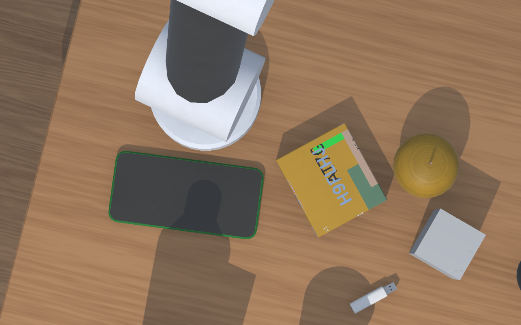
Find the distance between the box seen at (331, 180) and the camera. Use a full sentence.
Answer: Seen from the camera, the box seen at (331, 180) lies at a depth of 1.41 meters.
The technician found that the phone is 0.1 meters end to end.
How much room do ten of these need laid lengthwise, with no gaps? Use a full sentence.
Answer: It works out to 1 meter.
